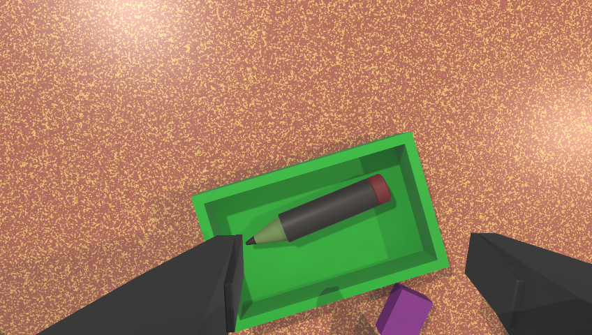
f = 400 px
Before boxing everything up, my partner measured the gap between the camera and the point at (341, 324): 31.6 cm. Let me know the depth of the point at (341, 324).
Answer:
31.6 cm.
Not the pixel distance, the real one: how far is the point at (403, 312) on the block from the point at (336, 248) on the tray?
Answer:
Approximately 6.8 cm.
